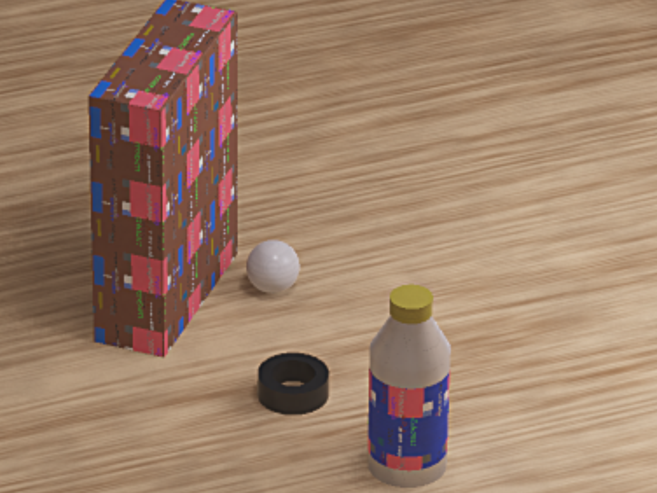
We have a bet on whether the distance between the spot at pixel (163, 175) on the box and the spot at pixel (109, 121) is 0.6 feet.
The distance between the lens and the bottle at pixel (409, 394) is 10.1 feet.
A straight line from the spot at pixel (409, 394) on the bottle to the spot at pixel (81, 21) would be 2.3 feet long.
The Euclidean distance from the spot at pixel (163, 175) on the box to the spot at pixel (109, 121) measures 0.2 feet.
